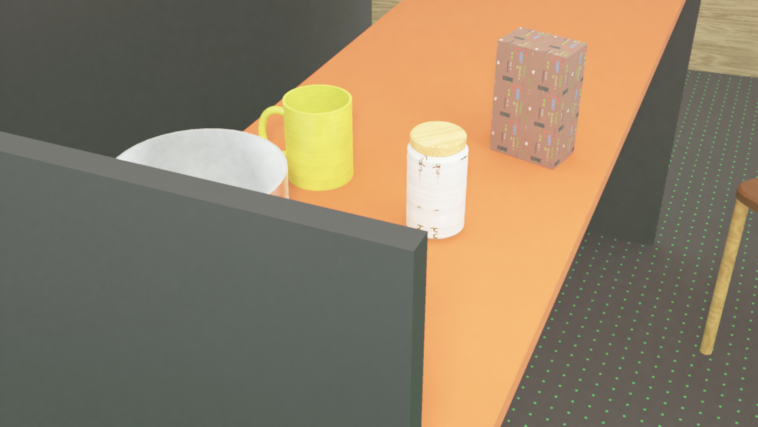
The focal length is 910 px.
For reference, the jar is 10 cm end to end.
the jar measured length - 10 cm
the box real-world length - 13 cm
